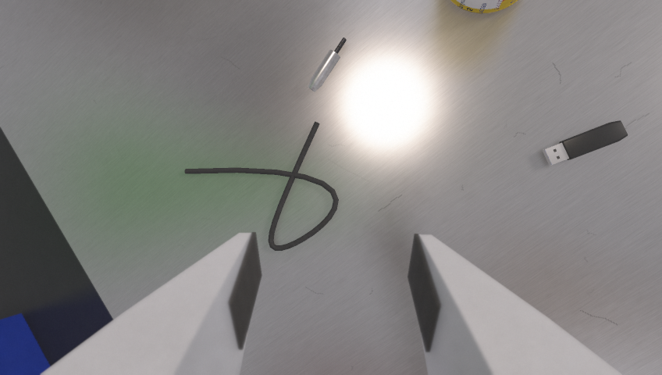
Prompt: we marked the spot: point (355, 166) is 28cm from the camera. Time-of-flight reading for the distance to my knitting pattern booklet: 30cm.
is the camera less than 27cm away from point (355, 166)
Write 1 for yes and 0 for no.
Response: 0

